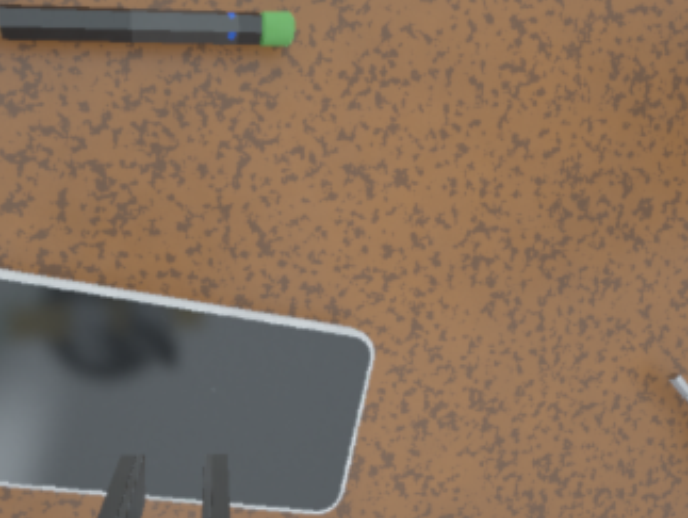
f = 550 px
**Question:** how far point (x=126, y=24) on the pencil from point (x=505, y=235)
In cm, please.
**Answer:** Around 15 cm

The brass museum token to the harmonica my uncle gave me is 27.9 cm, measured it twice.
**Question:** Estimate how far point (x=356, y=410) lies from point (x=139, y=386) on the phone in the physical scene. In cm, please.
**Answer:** Around 7.6 cm

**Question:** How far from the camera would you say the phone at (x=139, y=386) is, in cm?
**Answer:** Around 16.4 cm

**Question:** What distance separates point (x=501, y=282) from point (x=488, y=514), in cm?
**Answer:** Around 9.3 cm

